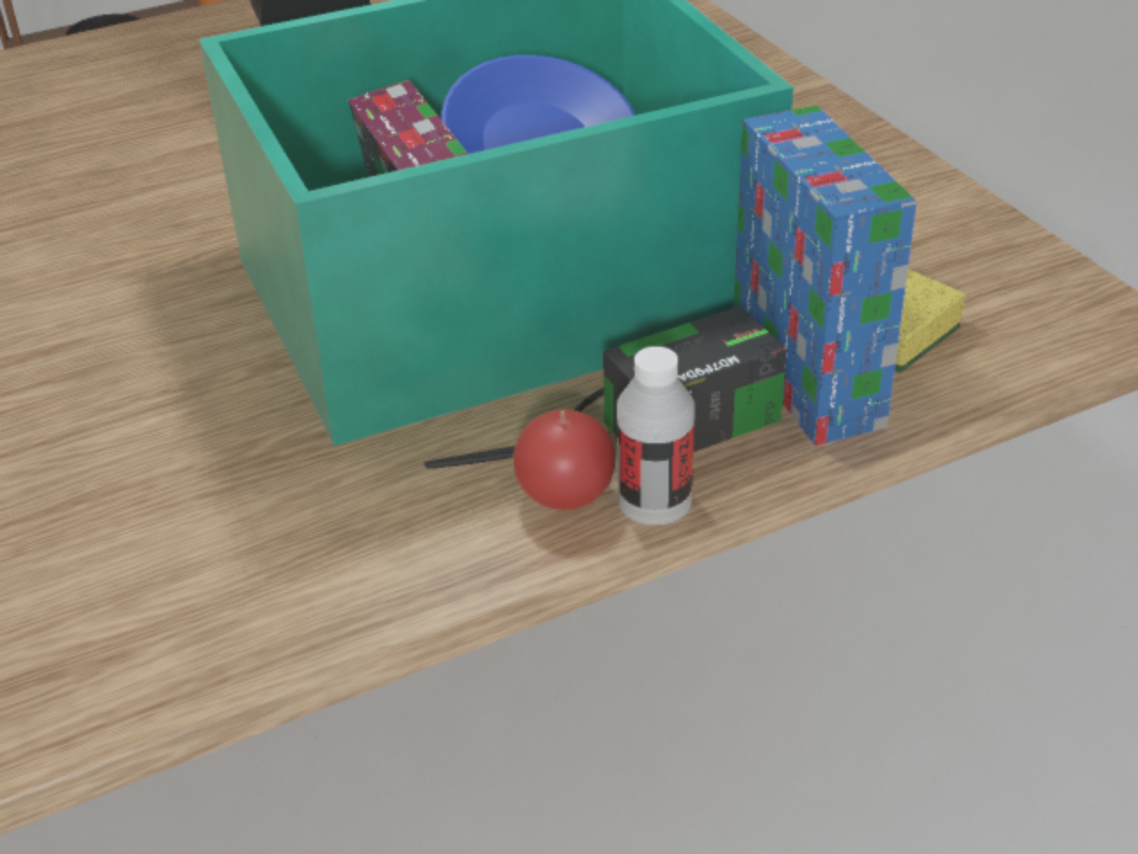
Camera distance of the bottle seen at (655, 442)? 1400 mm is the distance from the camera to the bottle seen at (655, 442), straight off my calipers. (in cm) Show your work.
Distance from the camera = 140.0 cm (your figure)
There's nothing to calculate: the depth is 140.0 cm.
